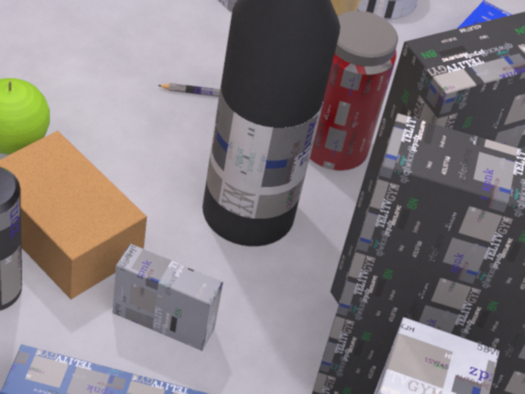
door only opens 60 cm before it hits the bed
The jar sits 110 cm from the camera.
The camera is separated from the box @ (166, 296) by 99 cm.
